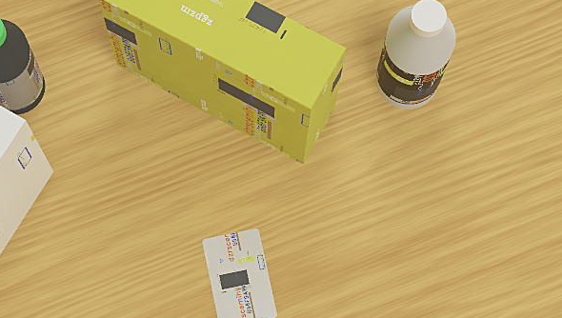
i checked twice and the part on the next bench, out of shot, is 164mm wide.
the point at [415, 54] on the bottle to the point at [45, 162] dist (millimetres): 350
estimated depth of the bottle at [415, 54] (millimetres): 1155
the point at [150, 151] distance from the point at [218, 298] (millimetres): 156
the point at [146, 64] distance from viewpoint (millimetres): 1225
